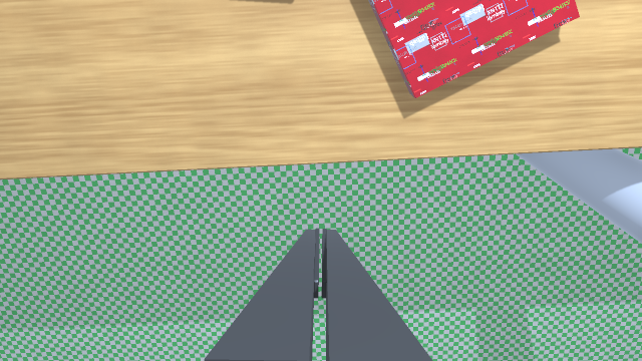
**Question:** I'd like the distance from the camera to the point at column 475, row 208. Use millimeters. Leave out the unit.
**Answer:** 1329

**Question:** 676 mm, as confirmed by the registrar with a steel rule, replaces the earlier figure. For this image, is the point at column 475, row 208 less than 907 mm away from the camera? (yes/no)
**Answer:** yes

